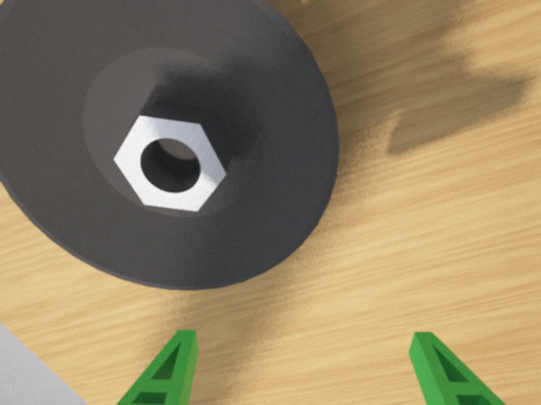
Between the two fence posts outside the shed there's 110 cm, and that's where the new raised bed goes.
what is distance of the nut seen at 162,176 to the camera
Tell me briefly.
The depth of the nut seen at 162,176 is 16 cm.

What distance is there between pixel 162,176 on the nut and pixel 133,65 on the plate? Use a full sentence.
The 3D distance between pixel 162,176 on the nut and pixel 133,65 on the plate comes to 4.6 cm.

